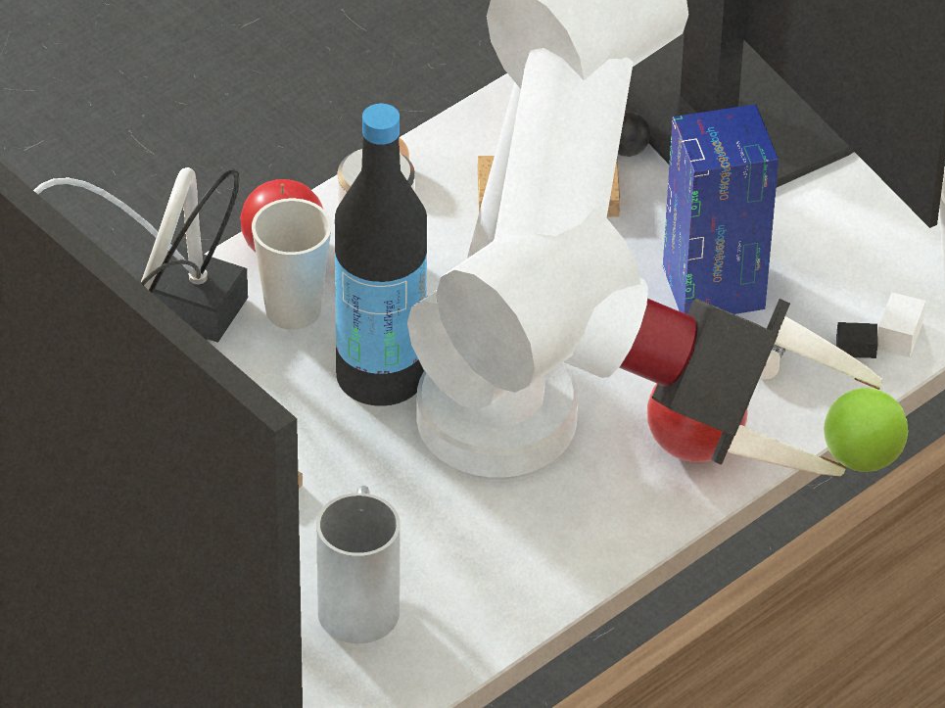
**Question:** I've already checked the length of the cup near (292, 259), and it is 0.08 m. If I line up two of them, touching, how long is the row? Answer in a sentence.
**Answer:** That comes to 0.16 m.

